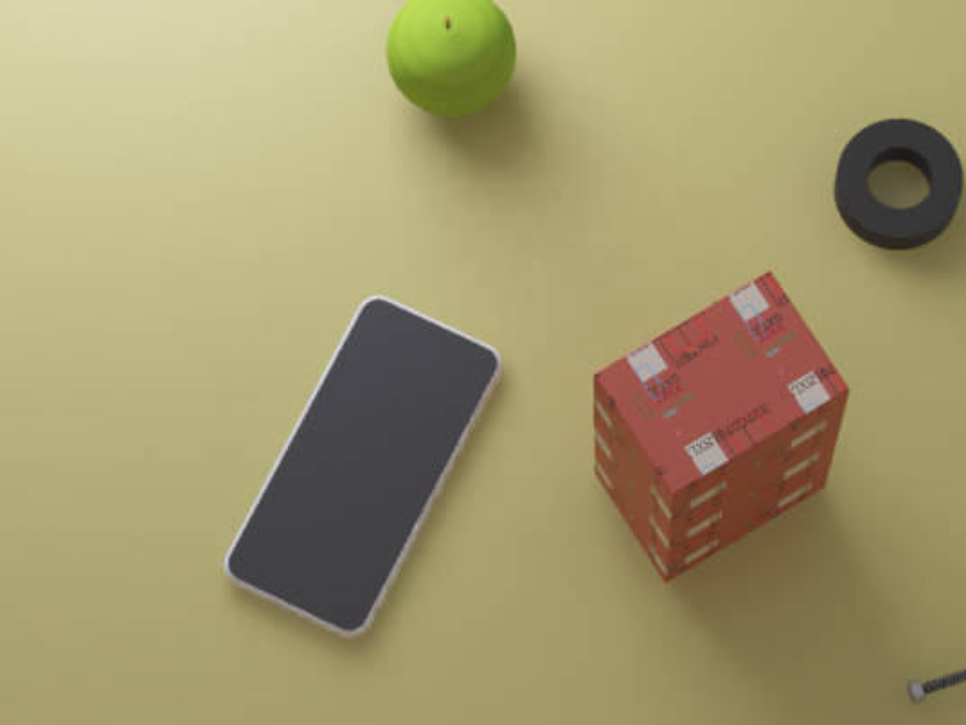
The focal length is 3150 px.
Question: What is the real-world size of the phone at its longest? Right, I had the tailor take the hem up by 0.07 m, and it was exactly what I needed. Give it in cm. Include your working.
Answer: Depth ≈ 151.0 cm
Edge pixels: (288, 610), (437, 322)
Size in the image = √((437 - 288)² + (610 - 322)²) = 324 px
Physical size = depth × size in the image / focal length = 151.0 × 324 / 3150 = 15.5 cm
